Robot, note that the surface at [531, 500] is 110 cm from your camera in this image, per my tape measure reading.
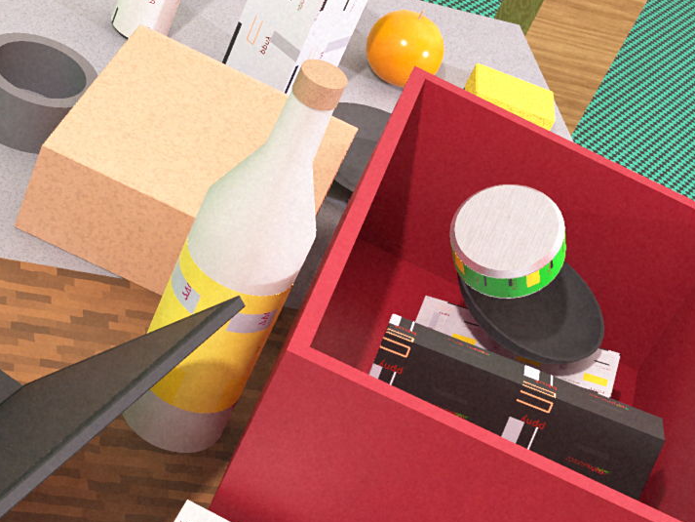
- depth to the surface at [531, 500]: 110 cm.
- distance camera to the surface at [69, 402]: 104.3 cm.
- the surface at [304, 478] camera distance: 113.4 cm.
